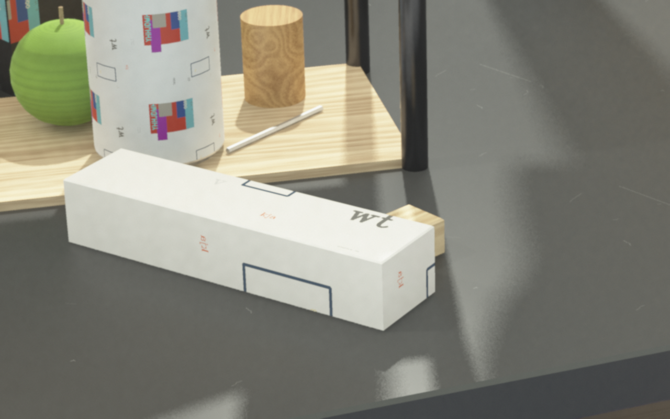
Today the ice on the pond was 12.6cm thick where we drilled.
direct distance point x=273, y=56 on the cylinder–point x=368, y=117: 6.7cm.
